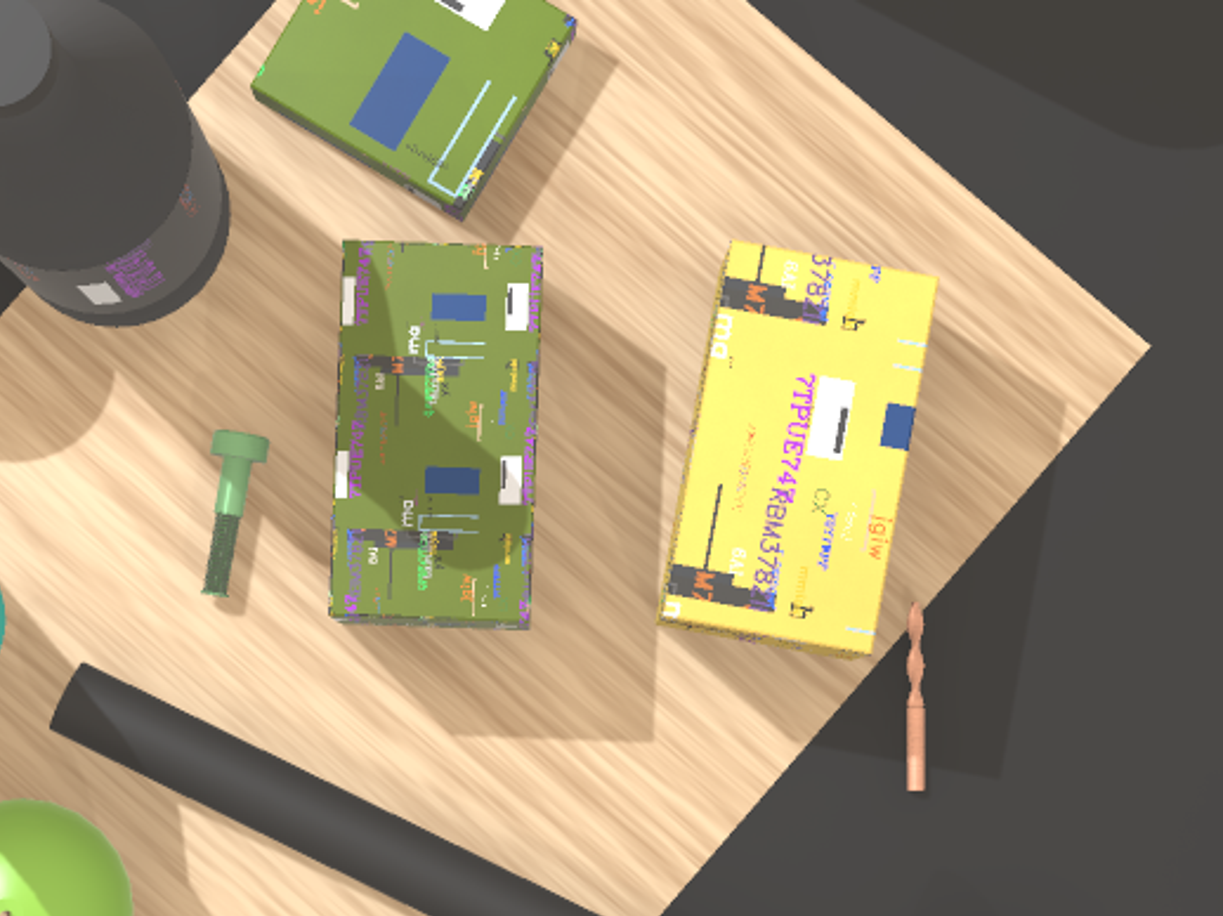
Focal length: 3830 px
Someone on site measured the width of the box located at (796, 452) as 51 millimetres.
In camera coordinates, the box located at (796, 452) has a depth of 900 millimetres.
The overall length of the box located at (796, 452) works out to 92 millimetres.
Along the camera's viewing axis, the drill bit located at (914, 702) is 954 millimetres out.
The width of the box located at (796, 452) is 51 millimetres.
